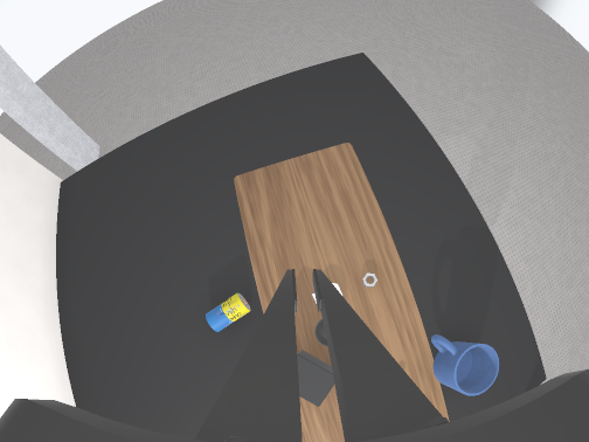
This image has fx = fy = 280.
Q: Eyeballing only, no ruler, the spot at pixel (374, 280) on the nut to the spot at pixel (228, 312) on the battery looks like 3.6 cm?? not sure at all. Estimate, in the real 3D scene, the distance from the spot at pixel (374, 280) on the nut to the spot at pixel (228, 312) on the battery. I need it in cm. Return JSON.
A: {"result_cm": 21.5}
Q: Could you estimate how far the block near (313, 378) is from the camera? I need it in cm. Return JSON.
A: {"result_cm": 31.3}
